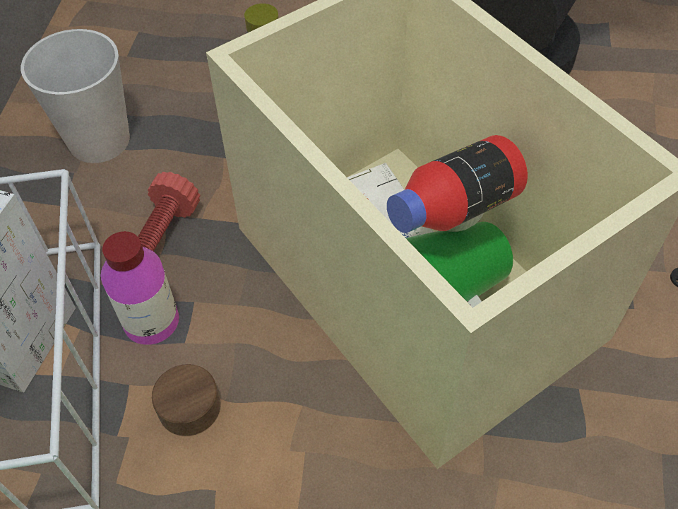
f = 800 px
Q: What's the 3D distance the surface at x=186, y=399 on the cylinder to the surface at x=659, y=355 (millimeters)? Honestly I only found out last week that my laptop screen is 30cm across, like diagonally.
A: 407
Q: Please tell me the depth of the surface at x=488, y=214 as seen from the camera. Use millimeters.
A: 753
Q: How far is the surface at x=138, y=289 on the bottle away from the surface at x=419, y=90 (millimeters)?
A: 313
